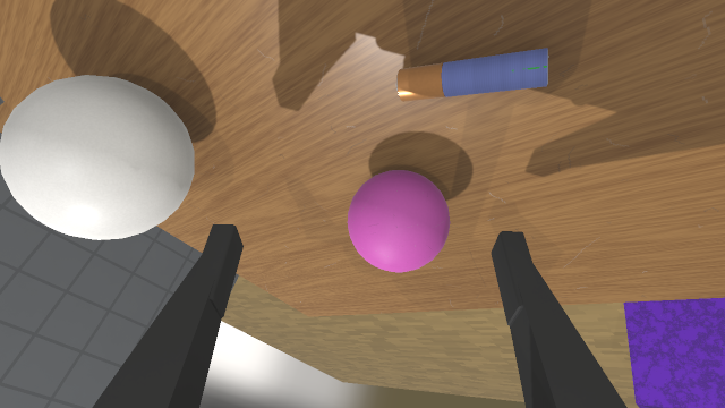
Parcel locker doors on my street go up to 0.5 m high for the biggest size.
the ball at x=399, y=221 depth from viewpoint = 0.14 m
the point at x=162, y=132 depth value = 0.15 m
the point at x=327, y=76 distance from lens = 0.14 m
